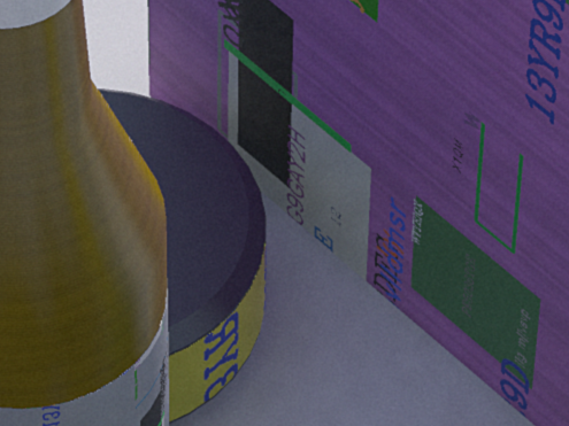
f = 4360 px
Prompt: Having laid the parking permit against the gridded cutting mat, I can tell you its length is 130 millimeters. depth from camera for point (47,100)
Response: 831 millimeters

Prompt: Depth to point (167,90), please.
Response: 1073 millimeters

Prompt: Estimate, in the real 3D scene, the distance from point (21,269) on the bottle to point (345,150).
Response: 180 millimeters

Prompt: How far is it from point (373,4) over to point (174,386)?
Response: 103 millimeters

